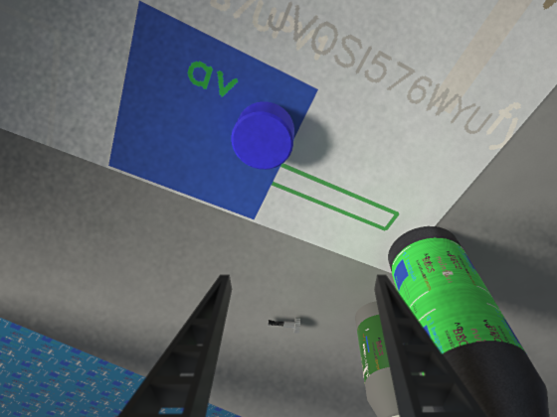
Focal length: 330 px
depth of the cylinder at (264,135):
19.7 centimeters
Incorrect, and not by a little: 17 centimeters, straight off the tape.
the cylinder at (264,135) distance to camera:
17 centimeters
